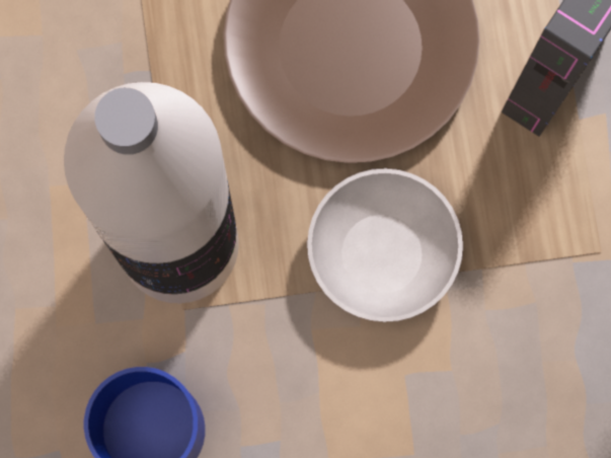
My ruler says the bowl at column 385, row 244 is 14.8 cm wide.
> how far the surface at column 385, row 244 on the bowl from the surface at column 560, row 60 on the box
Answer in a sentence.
It comes to 26.1 cm.
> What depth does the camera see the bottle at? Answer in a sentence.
That's 93.4 cm.
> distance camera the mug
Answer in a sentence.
It's 126.8 cm away.
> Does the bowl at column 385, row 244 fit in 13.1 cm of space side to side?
No.
